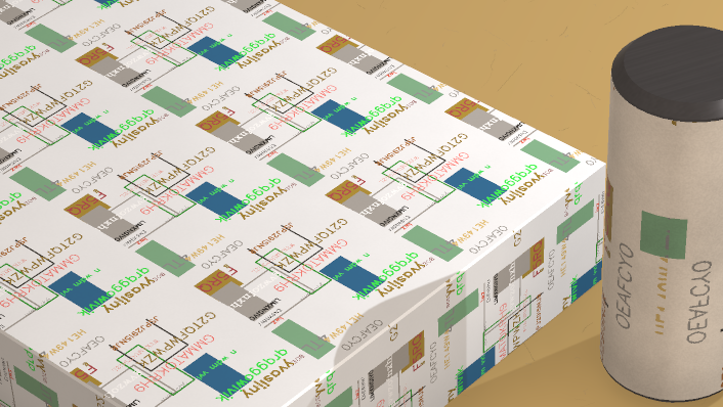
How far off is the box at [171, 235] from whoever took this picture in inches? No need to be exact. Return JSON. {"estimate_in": 34}
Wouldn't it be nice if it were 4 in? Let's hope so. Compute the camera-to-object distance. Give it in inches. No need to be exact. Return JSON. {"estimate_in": 34}
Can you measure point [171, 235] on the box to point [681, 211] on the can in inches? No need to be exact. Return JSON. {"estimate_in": 7}
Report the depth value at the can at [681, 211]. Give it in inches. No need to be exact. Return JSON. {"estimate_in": 32}
